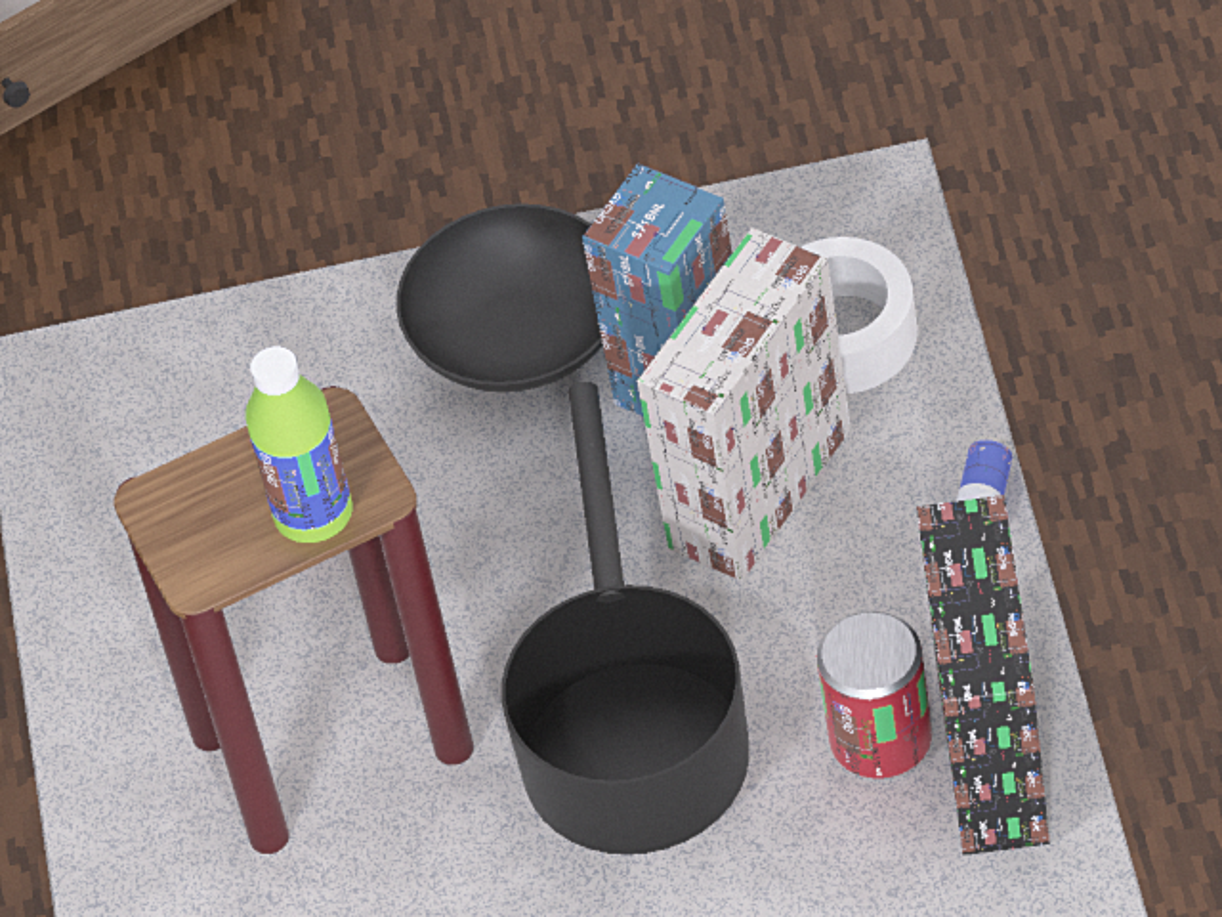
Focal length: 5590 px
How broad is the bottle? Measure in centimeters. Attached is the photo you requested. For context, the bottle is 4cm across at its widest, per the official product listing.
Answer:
No need to estimate: it's 4cm.
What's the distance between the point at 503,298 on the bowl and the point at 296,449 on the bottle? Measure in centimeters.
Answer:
It comes to 46cm.
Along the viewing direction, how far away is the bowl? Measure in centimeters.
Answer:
It's 329cm away.
